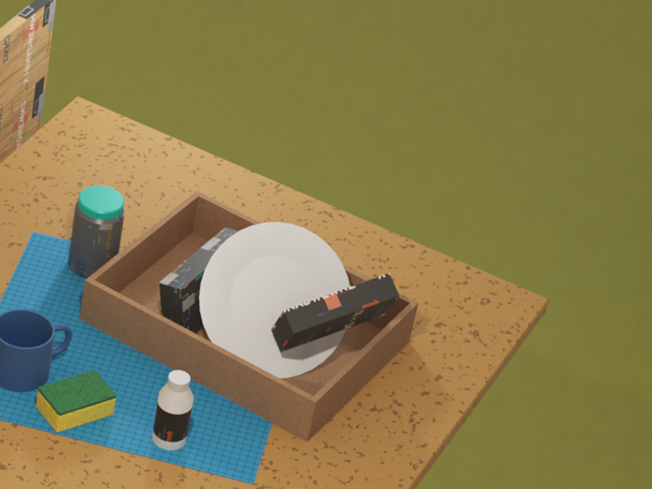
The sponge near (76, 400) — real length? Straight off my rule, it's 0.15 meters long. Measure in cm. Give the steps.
Physical size = 15.0 cm (given)
There's nothing to calculate: the length is 15.0 cm.
